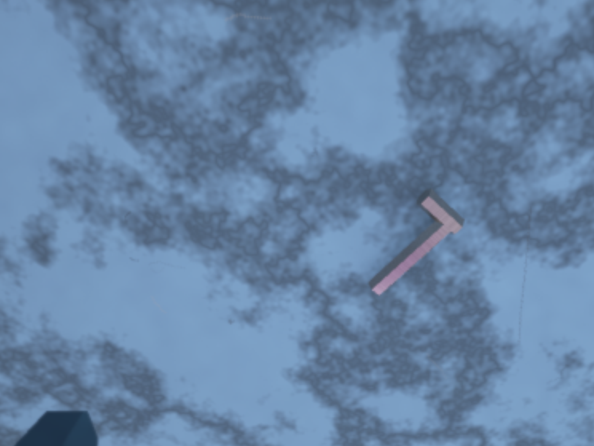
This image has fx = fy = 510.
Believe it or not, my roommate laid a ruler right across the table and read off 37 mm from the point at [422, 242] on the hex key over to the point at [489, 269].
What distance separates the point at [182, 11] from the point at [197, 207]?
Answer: 74 mm
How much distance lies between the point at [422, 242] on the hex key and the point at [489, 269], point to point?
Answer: 37 mm
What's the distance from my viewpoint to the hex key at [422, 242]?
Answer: 210 mm
